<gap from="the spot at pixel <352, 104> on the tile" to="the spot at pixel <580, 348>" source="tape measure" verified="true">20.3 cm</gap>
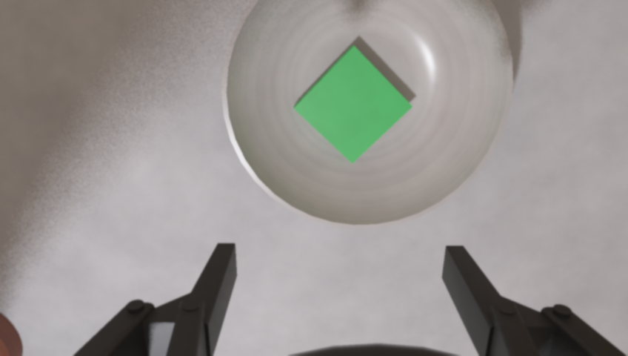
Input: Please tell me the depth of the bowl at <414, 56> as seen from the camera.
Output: 28.6 cm from the camera.
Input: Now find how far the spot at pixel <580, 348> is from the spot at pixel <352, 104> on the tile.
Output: Straight line: 20.3 cm.
